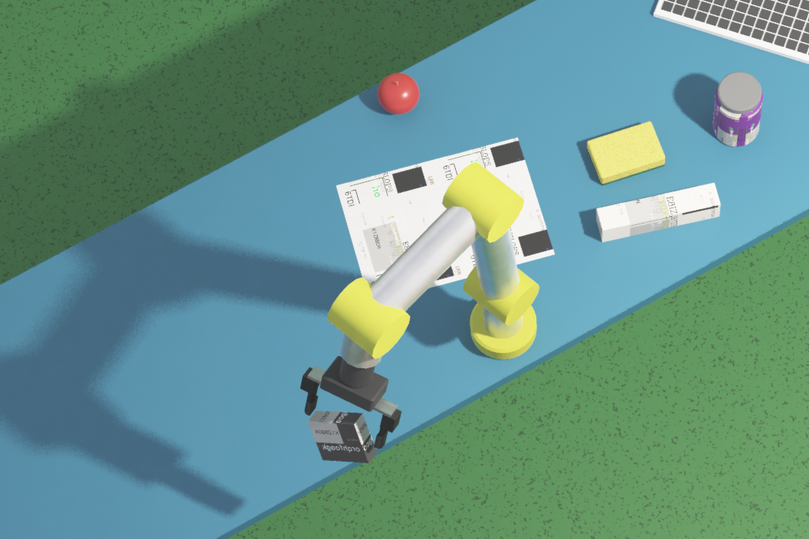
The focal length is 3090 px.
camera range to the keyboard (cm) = 494
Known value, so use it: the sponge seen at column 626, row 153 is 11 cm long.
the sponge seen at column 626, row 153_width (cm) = 8
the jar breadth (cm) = 7
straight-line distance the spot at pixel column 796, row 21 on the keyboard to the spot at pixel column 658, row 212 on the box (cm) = 42
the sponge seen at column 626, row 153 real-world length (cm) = 11
